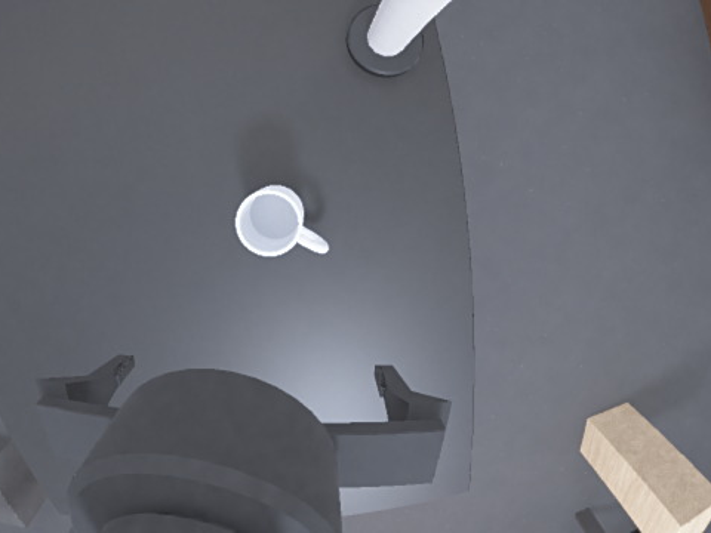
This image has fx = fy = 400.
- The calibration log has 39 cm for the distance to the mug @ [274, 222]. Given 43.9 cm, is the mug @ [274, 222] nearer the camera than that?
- yes
